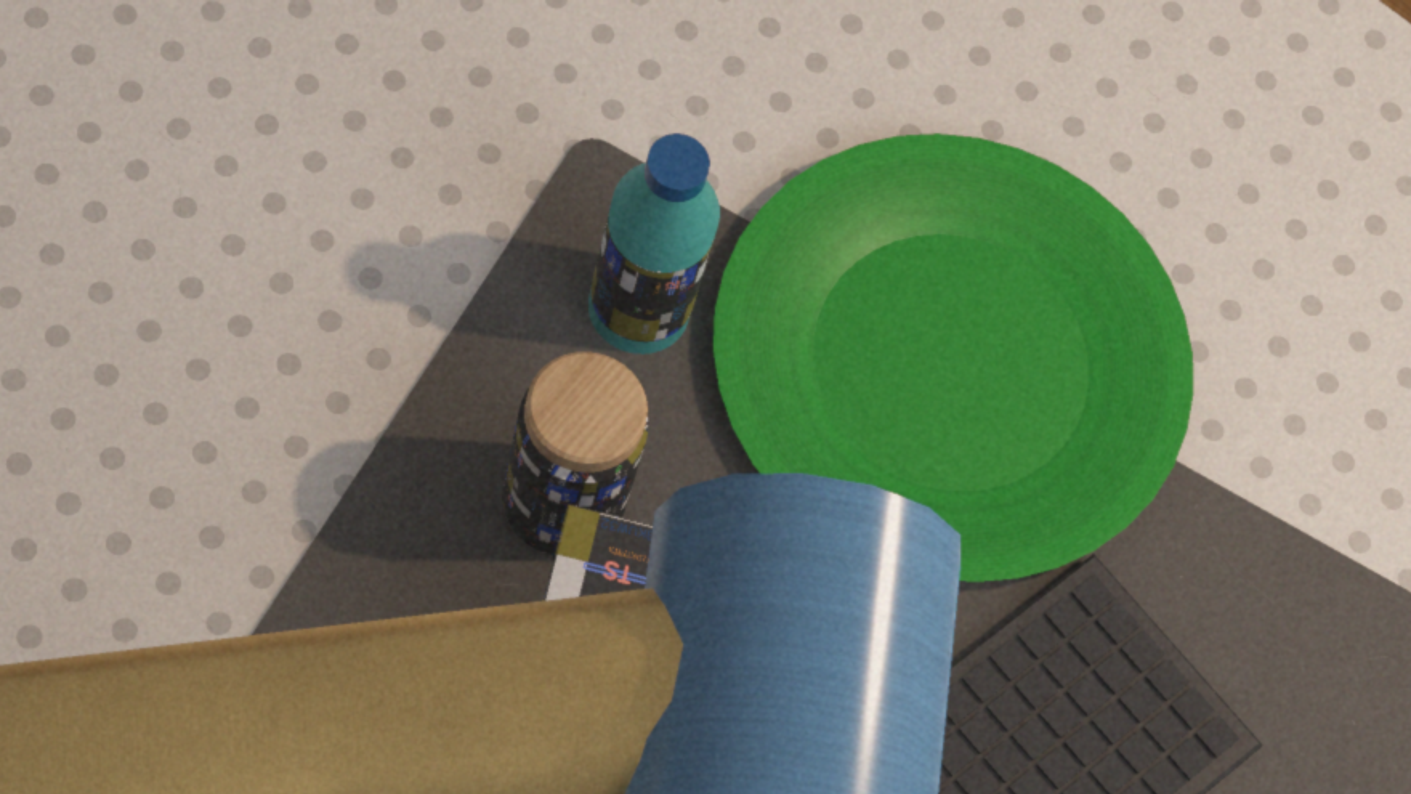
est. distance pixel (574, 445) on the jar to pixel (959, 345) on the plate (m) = 0.27
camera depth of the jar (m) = 1.53
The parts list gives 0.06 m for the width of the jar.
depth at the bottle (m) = 1.56
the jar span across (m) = 0.06
